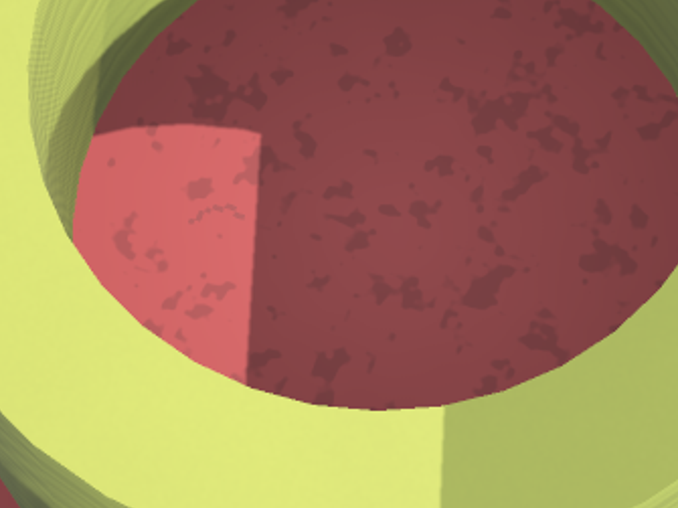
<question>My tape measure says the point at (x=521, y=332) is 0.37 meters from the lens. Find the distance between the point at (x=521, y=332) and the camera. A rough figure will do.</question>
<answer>0.37 meters</answer>
